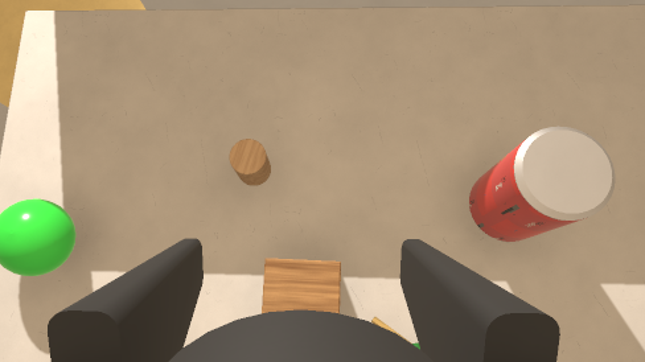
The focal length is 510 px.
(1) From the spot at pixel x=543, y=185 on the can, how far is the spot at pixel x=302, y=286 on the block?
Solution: 187 millimetres
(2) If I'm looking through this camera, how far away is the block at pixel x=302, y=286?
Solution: 397 millimetres
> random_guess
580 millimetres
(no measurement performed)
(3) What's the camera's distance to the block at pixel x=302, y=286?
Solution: 397 millimetres
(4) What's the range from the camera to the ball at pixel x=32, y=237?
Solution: 403 millimetres
